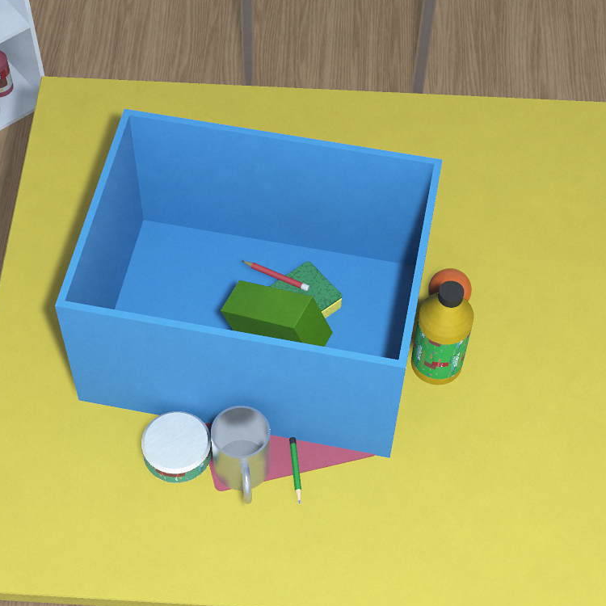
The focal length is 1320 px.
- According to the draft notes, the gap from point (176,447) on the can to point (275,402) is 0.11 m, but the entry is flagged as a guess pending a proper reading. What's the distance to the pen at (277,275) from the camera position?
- about 1.73 m
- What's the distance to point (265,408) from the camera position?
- about 1.59 m
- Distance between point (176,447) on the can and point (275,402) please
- about 0.13 m
